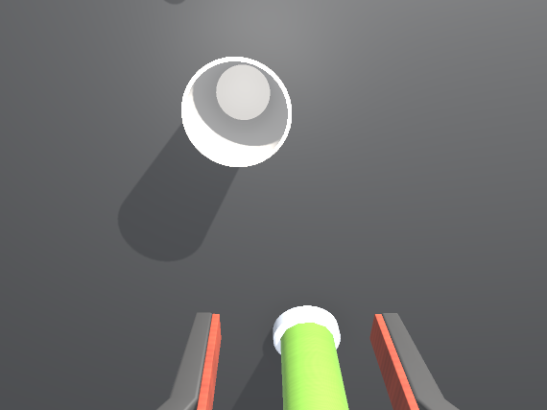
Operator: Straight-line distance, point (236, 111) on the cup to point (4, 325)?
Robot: ~44.7 centimetres
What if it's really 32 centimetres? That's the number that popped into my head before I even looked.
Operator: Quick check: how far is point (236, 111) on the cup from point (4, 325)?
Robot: ~44.7 centimetres
